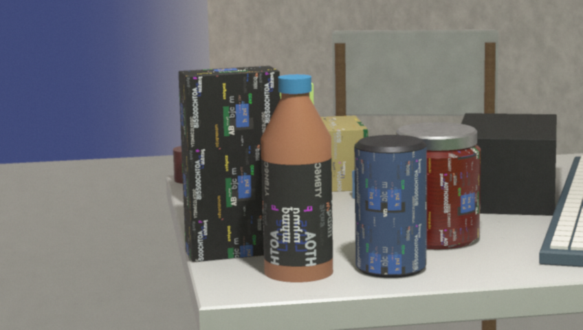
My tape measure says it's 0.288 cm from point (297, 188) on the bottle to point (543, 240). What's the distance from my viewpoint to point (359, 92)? It's roughly 3.322 m from the lens.
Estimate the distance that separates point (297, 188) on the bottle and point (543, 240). 0.288 cm can't be right. It looks like about 0.288 m.
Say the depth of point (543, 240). It's roughly 1.291 m from the lens.
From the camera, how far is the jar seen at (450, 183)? 1.246 m from the camera.
